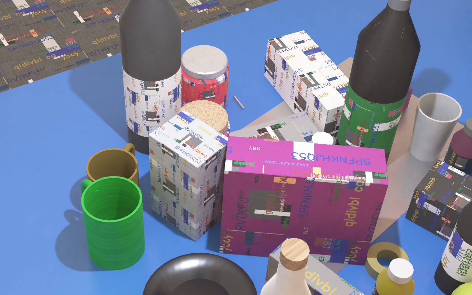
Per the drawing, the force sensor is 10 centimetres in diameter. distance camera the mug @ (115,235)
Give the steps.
Real size ≈ 13.1 cm
Endpoints: (110, 176), (116, 270)
Size in pixels = √((116 − 110)² + (270 − 176)²) = 94 px
Focal length ≈ 730 px
Depth = focal length × real size / size in pixels = 730 × 13.1 / 94 = 101.7 cm
